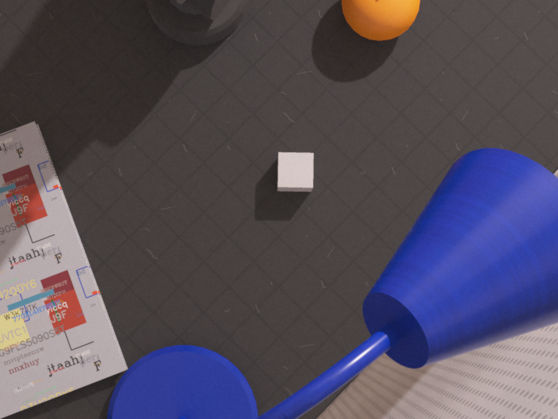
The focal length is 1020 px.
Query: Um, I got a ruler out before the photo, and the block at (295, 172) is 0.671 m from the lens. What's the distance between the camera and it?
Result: 0.671 m.
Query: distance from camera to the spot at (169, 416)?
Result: About 0.663 m.
